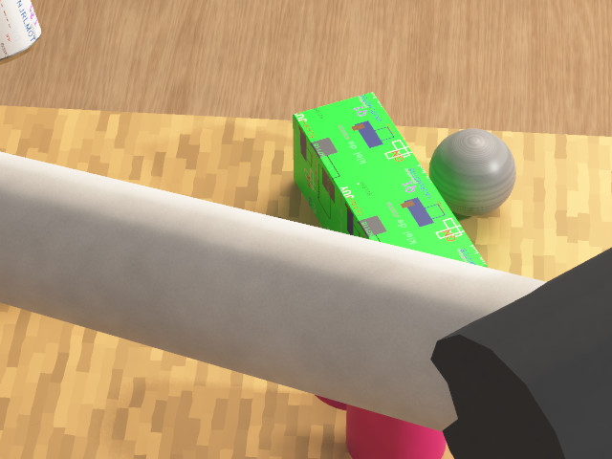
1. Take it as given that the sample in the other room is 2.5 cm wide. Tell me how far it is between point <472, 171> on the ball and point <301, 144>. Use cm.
From point <472, 171> on the ball to point <301, 144> it is 13.3 cm.
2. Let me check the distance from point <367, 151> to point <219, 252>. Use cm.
The Euclidean distance from point <367, 151> to point <219, 252> measures 68 cm.
